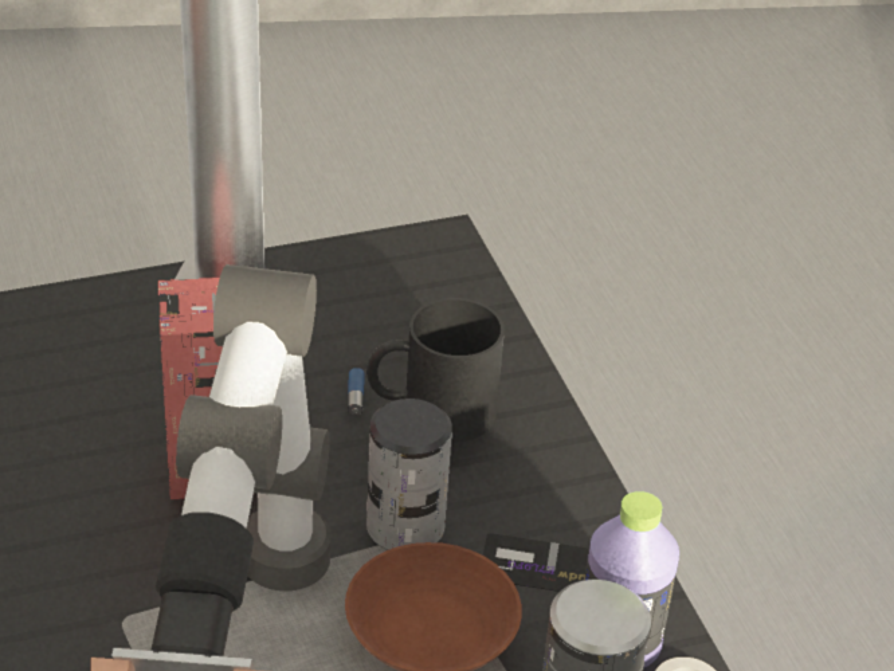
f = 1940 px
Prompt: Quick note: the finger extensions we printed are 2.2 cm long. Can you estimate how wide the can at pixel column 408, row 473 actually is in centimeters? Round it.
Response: Close to 6 cm.

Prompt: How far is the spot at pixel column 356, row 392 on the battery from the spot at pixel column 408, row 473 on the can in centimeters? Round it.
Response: roughly 21 cm

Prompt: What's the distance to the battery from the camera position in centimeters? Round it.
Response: 175 cm.

